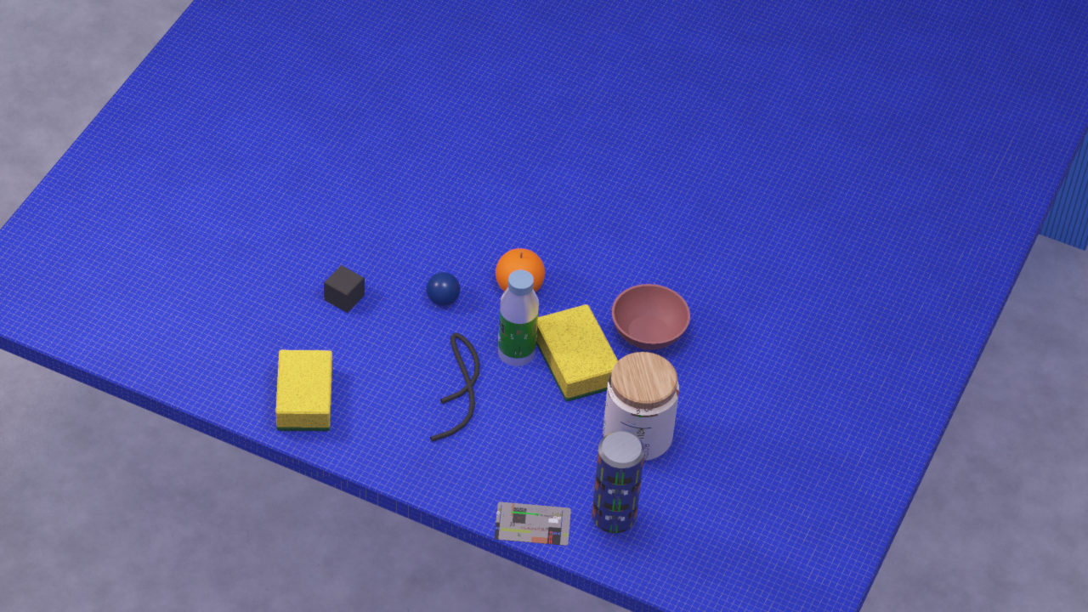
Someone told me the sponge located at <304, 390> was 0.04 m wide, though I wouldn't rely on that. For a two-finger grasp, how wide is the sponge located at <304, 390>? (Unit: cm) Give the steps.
Distance ~ 311.7 cm
Edges: (277, 390), (331, 390)
Apparent span = 331 - 277 = 54 px
Focal length ~ 2610 px
Physical span = distance * apparent span / focal length = 311.7 * 54 / 2610 = 6.4 cm
